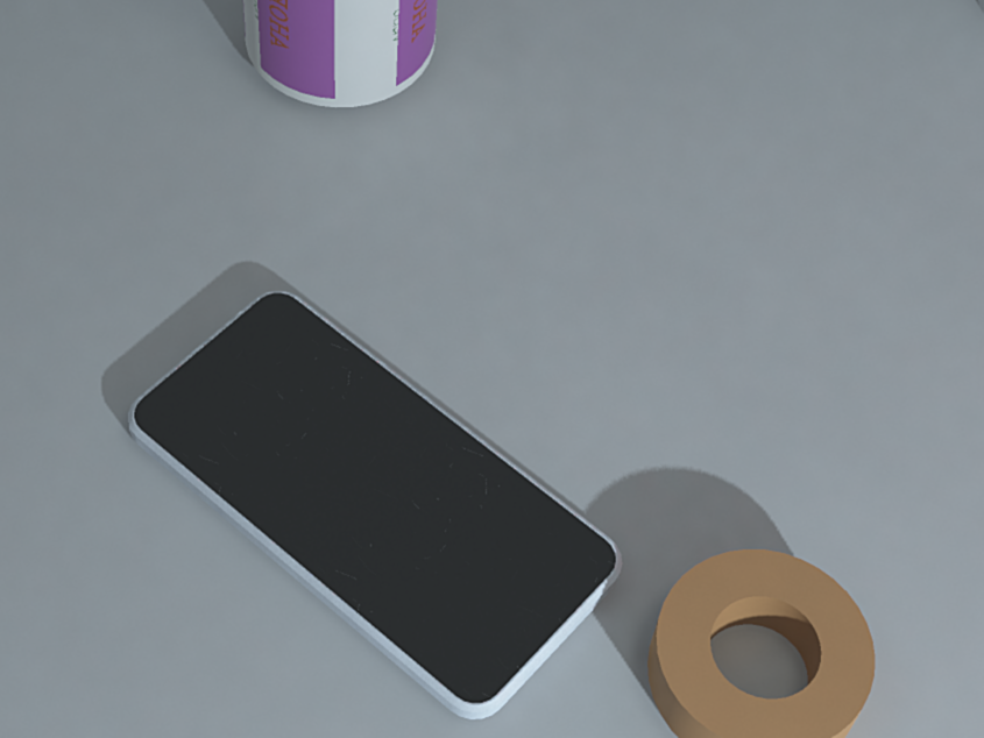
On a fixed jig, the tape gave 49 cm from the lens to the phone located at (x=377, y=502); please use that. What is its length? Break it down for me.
Distance = 49.0 cm (from the question)
Endpoints: (201, 344), (556, 647)
Apparent size = √((556 - 201)² + (647 - 344)²) = 467 px
Focal length ≈ 1870 px
Real size = distance · apparent size / focal length = 49.0 · 467 / 1870 = 12.2 cm
